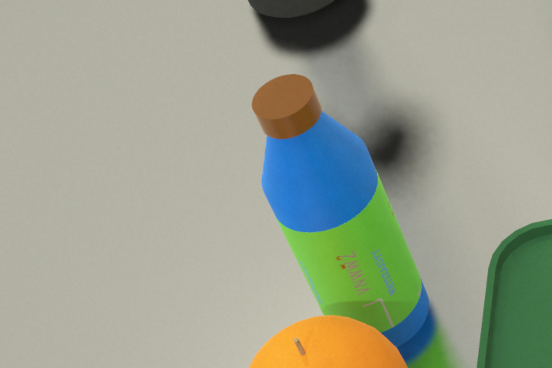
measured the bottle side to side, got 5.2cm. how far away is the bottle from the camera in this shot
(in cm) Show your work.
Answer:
Actual size ≈ 5.2 cm (your figure)
Endpoints: (285, 236), (384, 189)
Size in the image = √((384 - 285)² + (236 - 189)²) = 110 px
Focal length ≈ 1580 px
Depth = focal length · actual size / size in the image = 1580 · 5.2 / 110 = 74.7 cm
